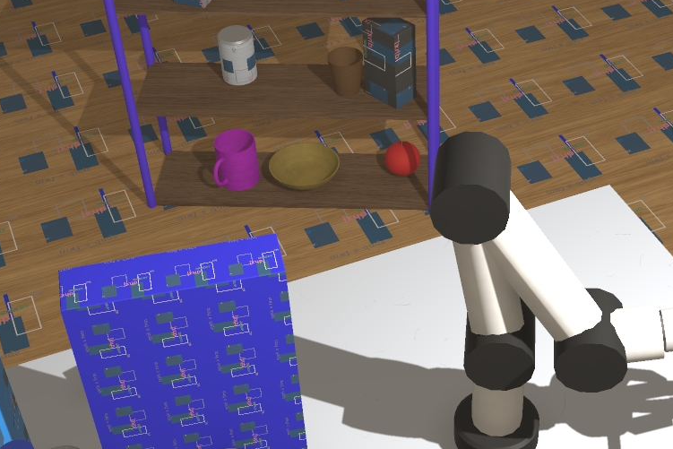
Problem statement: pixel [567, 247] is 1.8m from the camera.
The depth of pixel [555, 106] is 3.42m.
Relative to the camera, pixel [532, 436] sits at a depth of 1.49m.
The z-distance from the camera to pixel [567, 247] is 1.8m.
